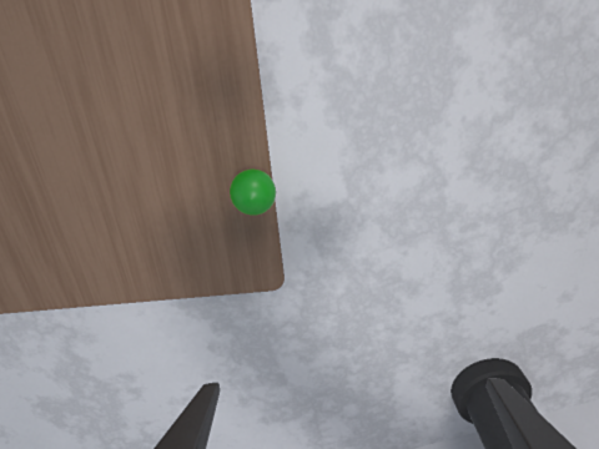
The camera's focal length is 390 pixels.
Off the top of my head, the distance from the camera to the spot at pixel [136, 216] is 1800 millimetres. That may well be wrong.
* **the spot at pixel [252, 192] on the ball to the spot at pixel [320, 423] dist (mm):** 333
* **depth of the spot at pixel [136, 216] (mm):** 374
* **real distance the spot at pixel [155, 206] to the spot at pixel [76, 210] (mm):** 72
